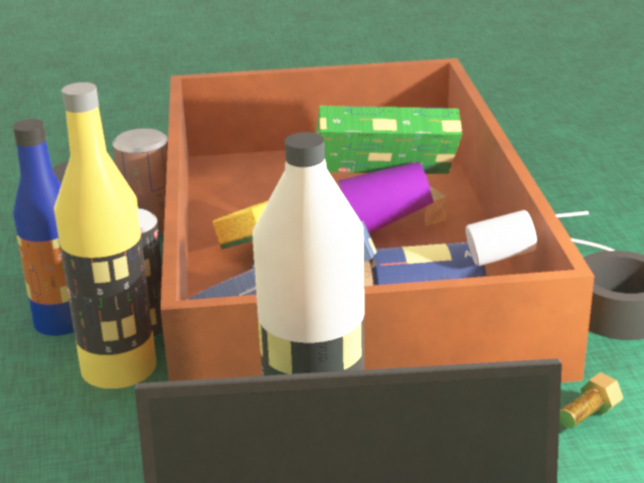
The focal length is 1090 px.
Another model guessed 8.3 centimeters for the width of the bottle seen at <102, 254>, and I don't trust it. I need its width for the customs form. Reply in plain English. Probably around 7.4 centimeters.
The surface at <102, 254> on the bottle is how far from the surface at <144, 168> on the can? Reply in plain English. I'd say 30.8 centimeters.
